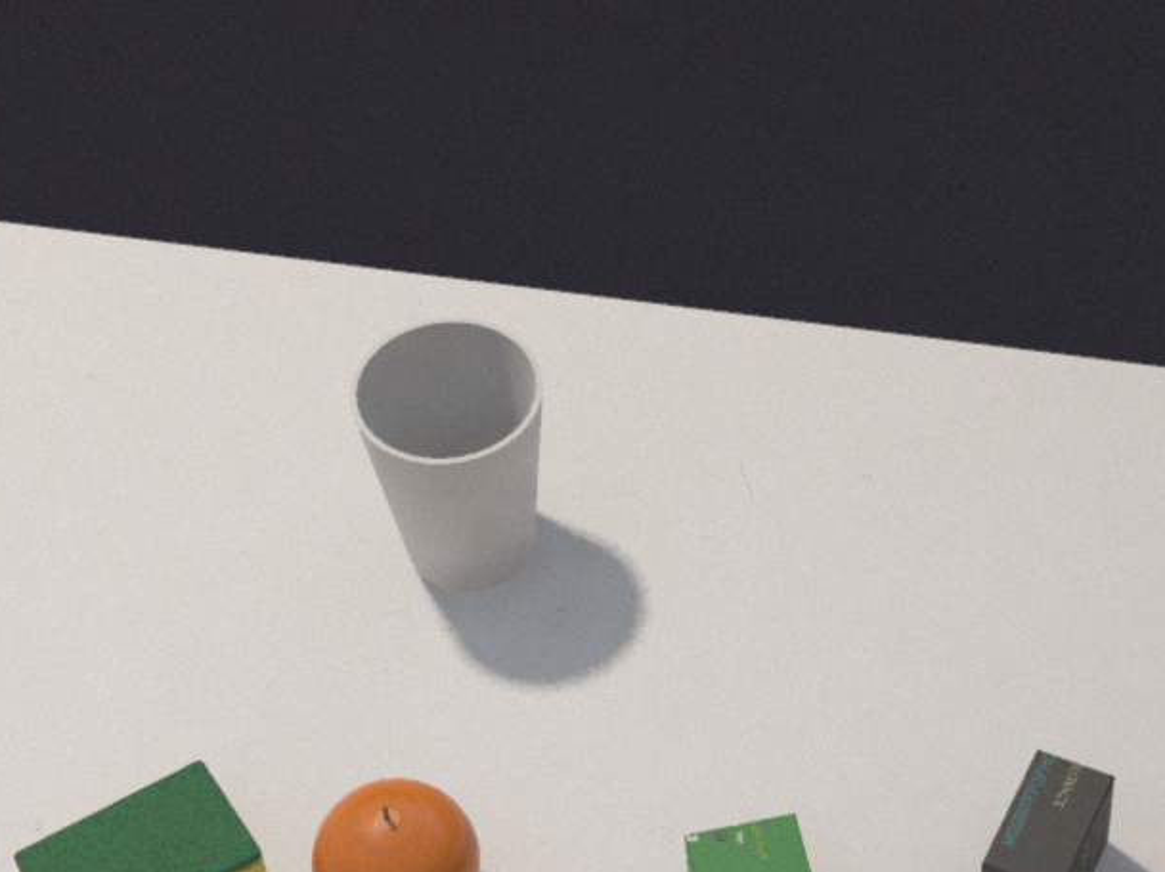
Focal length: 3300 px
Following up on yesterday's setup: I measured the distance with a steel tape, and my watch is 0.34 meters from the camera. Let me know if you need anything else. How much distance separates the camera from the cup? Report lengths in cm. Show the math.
Physical size ≈ 13.0 cm
Edges: (446, 318), (446, 588)
Size in the image = 588 - 318 = 270 px
Distance from the camera = focal length × physical size / size in the image = 3300 × 13.0 / 270 = 158.9 cm
